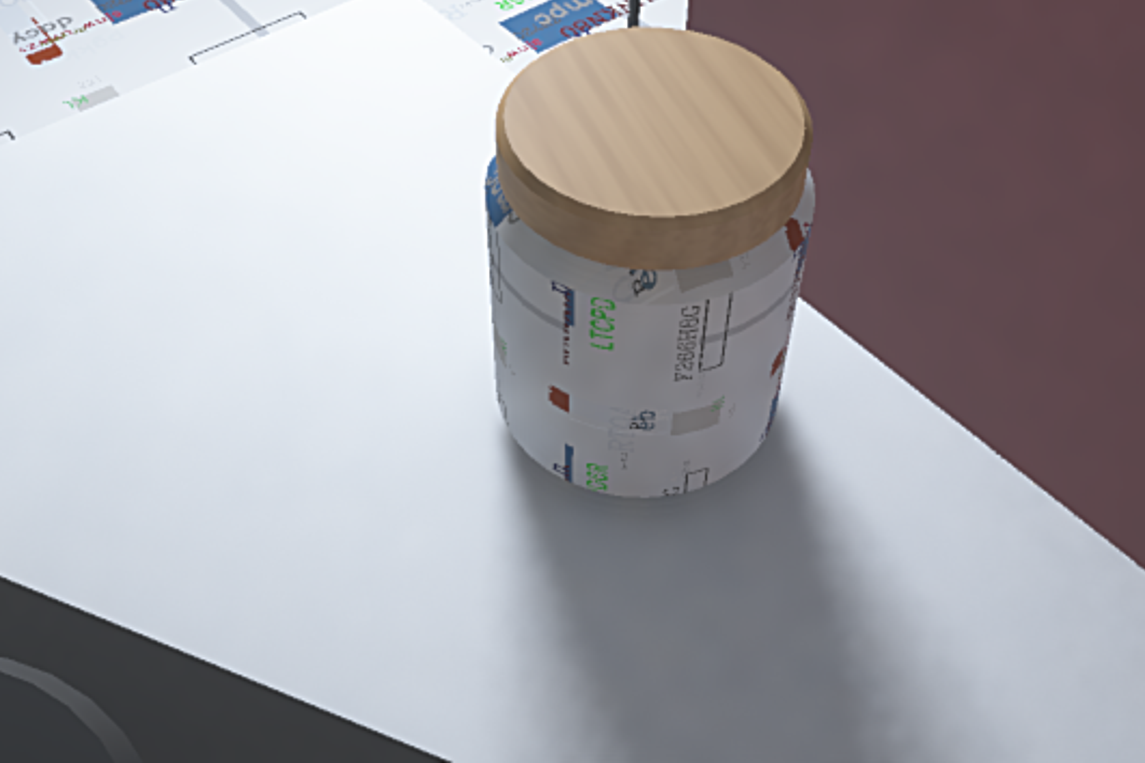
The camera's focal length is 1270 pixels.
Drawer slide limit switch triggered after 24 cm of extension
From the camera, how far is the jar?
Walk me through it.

Physical span ≈ 6.8 cm
Edges: (490, 261), (803, 261)
Span in pixels = 803 - 490 = 313 px
Distance from the camera = focal length * physical span / span in pixels = 1270 * 6.8 / 313 = 27.6 cm
